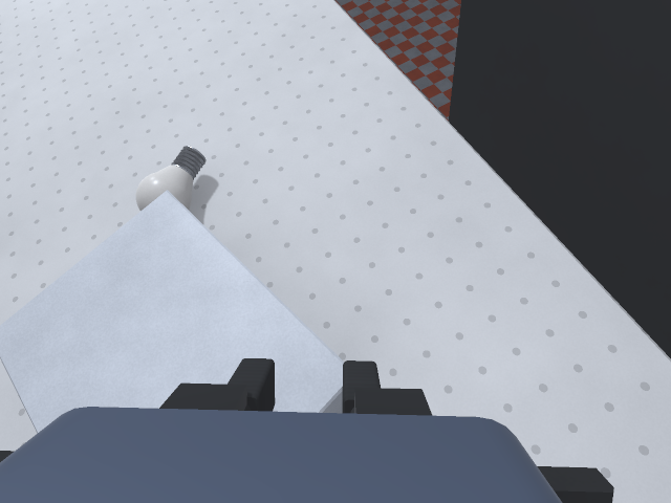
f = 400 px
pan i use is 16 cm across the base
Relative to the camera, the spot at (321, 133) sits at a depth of 23.1 cm.
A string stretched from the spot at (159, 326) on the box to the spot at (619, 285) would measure 75.7 cm.
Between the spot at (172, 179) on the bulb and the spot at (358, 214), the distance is 9.5 cm.
